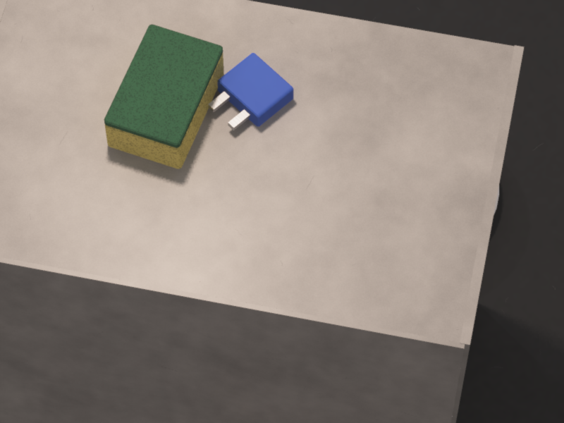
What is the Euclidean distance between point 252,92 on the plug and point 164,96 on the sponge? roughly 7 centimetres
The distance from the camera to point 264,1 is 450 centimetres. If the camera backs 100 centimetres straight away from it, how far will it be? 550 centimetres
